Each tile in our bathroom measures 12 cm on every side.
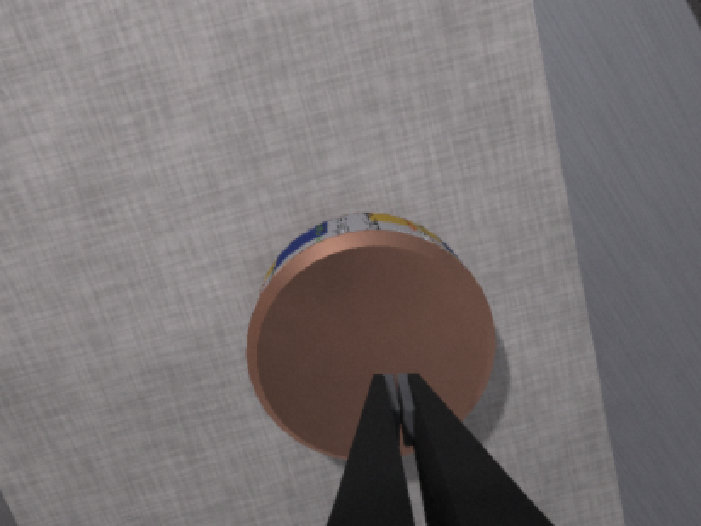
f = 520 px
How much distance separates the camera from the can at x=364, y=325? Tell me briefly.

17.1 cm or so.

